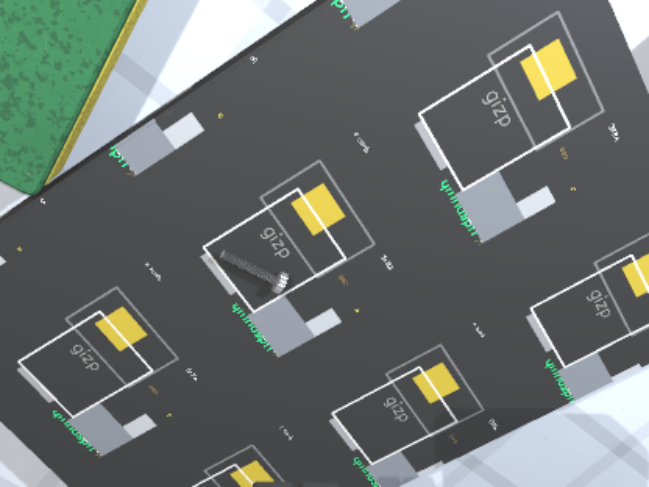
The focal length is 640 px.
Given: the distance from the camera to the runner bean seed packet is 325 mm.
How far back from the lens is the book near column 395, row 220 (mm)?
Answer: 205
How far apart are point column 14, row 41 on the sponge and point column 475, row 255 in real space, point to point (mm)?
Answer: 154
